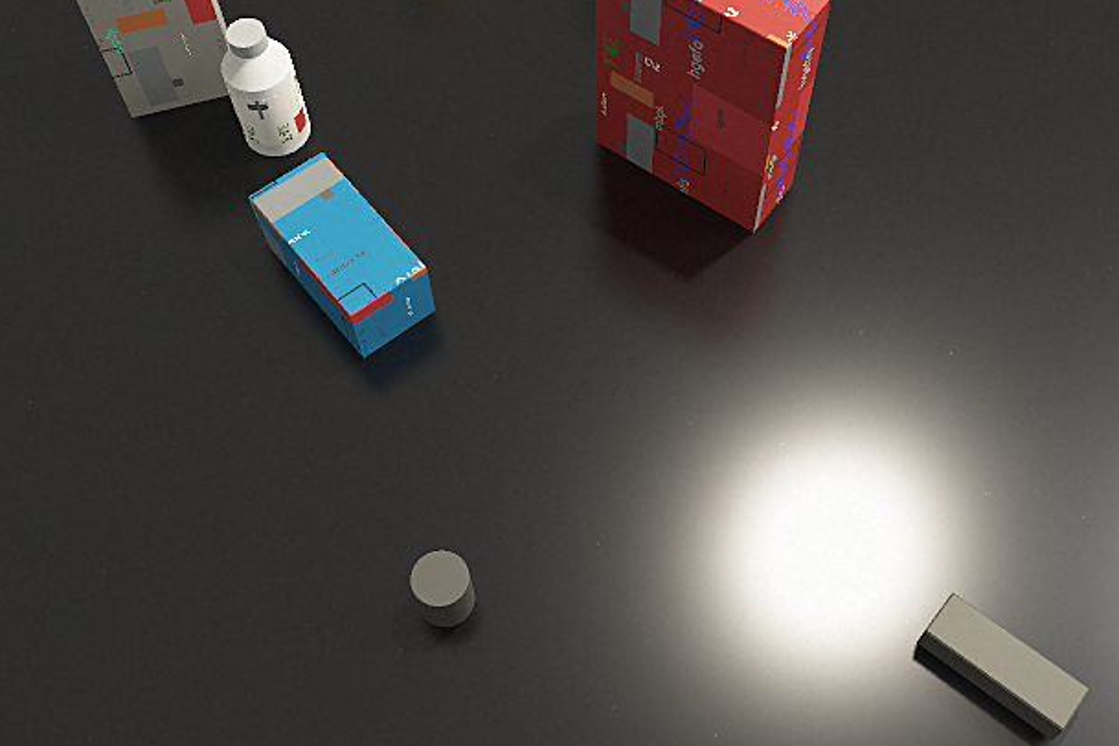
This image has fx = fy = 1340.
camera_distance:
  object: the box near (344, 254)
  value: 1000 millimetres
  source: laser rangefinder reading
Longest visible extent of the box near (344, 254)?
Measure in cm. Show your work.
Depth ~ 100.0 cm, as given
Endpoints: (281, 179), (407, 327)
Size in pixels = sqrt((407 - 281)**2 + (327 - 179)**2) = 194 px
Physical size = depth * size in pixels / focal length = 100.0 * 194 / 1340 = 14.5 cm
